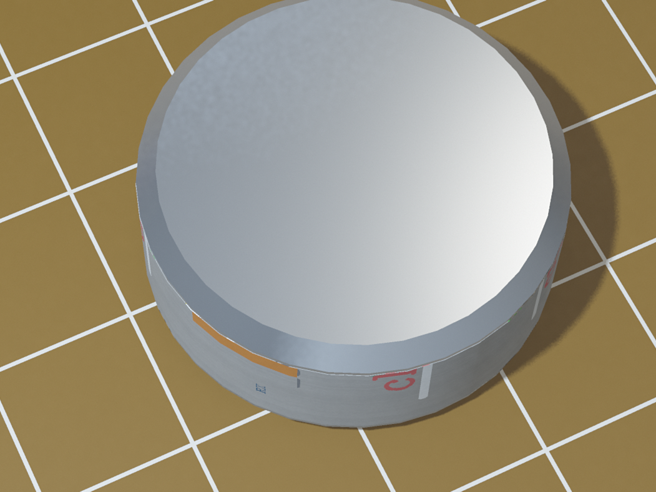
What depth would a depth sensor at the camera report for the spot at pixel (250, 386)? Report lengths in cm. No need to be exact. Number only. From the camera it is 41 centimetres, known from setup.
41
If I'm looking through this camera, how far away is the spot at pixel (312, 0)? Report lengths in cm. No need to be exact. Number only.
42
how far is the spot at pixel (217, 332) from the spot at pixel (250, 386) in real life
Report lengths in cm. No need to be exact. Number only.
2
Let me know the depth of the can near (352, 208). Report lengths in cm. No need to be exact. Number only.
40
